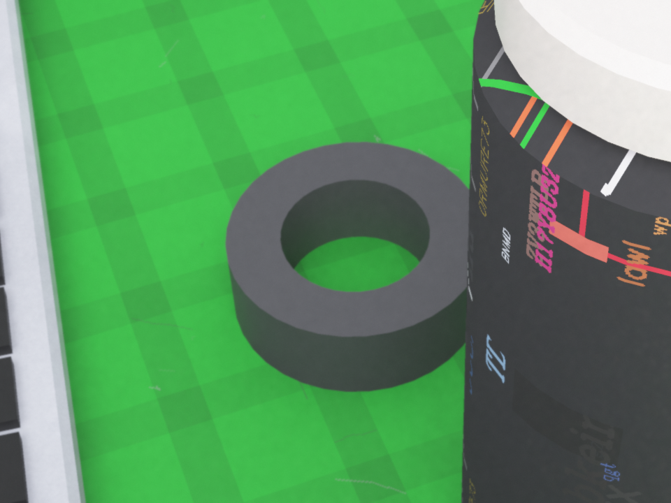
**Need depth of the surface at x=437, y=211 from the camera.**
335 millimeters.

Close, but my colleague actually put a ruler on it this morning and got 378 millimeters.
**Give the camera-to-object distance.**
378 millimeters.

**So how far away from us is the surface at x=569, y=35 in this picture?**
204 millimeters.

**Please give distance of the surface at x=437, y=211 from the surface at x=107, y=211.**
92 millimeters.

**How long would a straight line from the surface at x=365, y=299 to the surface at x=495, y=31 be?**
137 millimeters.

